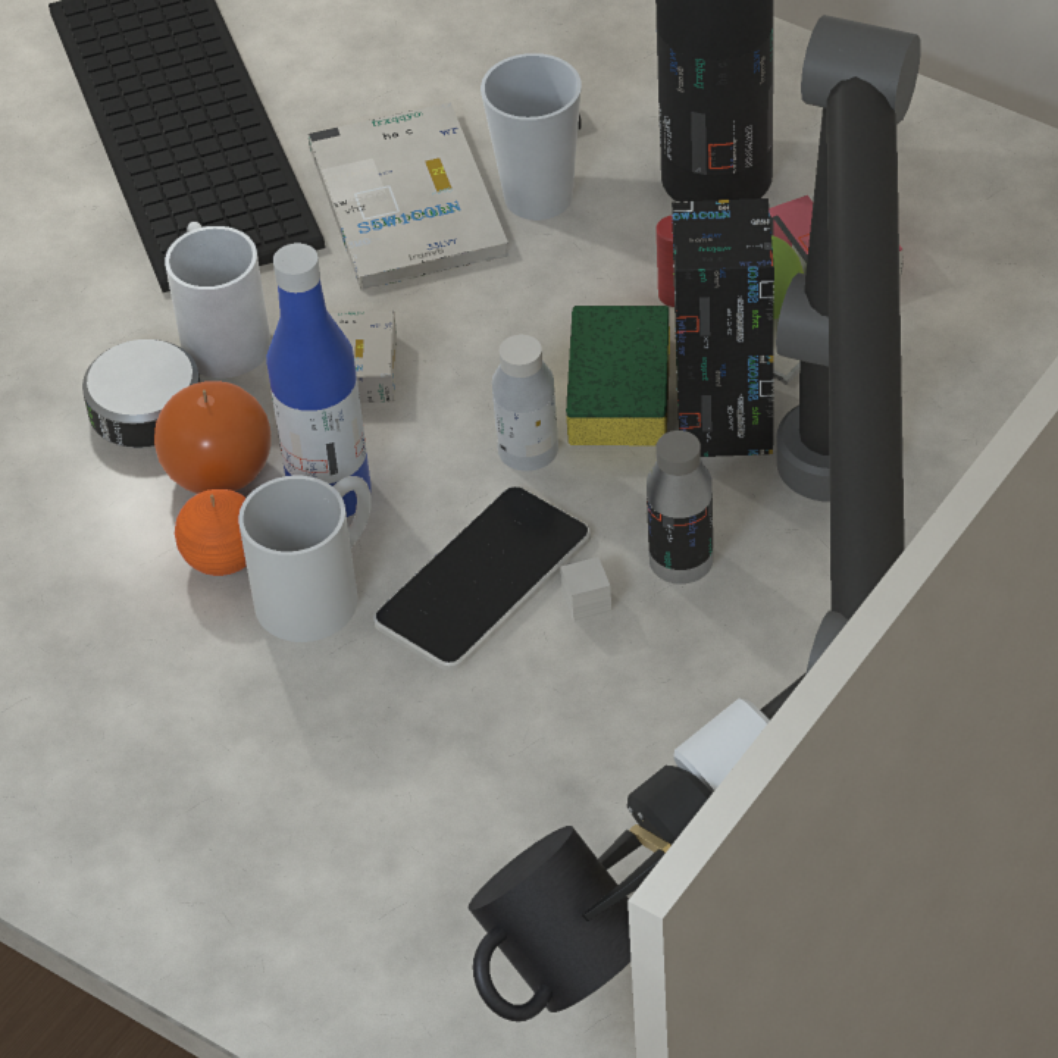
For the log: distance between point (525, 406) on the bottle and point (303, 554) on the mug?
0.21 m
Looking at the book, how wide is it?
0.12 m
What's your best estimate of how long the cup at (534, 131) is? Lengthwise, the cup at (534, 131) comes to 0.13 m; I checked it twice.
0.13 m
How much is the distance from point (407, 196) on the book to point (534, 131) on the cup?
0.14 m
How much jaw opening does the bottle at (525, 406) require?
0.04 m
